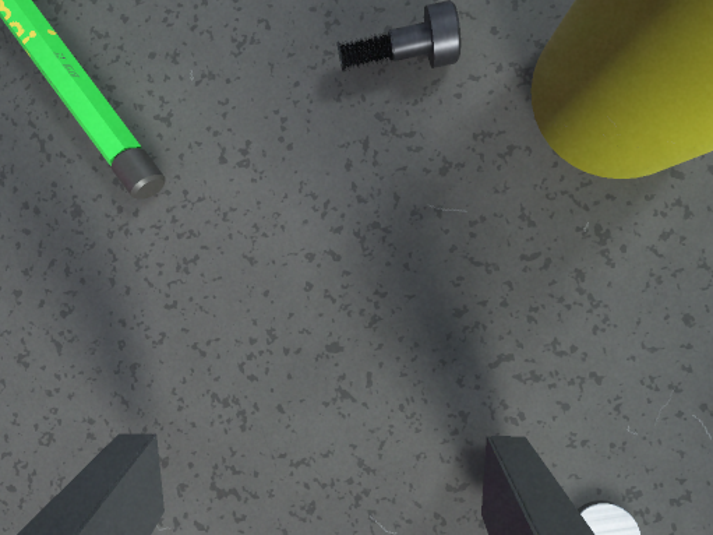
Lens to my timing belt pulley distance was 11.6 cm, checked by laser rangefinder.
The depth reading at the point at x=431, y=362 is 12.4 cm.
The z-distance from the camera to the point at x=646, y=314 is 11.9 cm.
